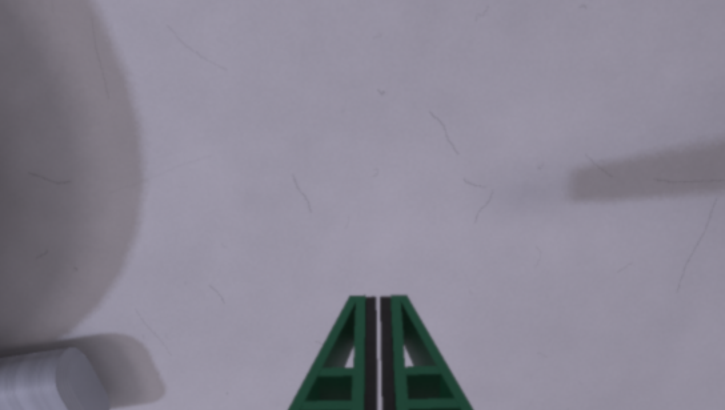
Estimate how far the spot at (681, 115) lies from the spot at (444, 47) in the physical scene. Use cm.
~6 cm.
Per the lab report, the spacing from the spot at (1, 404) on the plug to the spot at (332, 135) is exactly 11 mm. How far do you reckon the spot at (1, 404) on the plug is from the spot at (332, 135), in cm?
It looks closer to 11 cm, so I'd double-check that 11 mm.
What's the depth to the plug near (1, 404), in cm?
~16 cm.
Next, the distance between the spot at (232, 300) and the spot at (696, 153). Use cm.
~12 cm.
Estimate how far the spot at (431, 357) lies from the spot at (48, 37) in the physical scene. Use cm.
~10 cm.
